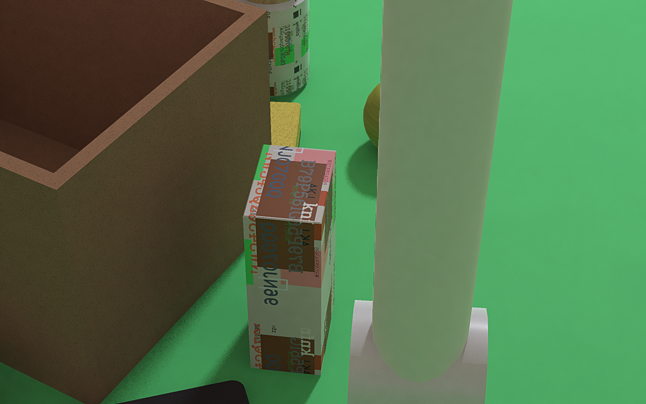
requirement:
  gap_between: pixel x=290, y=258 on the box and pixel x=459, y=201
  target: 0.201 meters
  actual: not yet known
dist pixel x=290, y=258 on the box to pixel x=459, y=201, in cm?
27.4 centimeters

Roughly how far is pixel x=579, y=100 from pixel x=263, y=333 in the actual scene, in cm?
48.4 centimeters

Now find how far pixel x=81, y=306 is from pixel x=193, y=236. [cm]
14.1 centimeters

